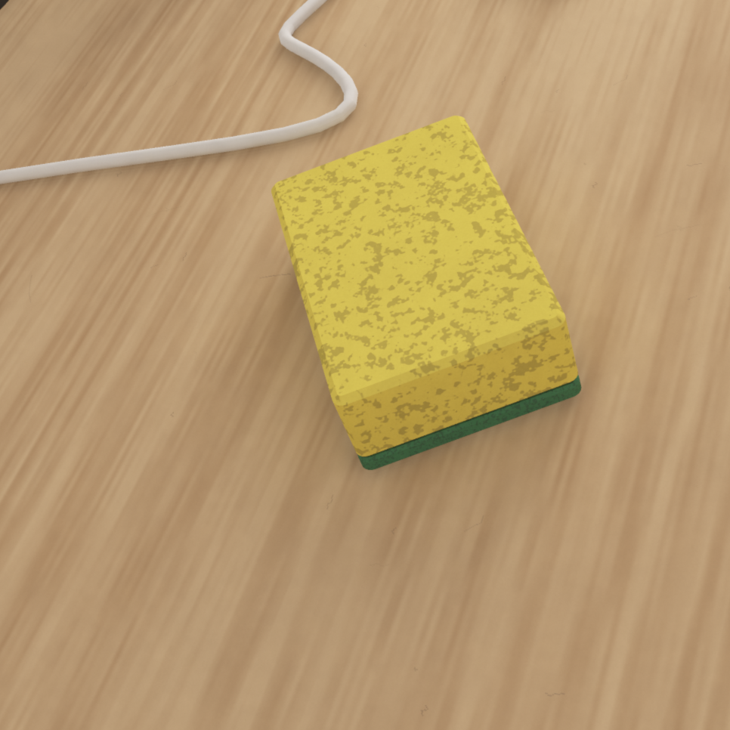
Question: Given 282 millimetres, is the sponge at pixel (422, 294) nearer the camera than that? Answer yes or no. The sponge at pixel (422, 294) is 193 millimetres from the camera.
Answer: yes

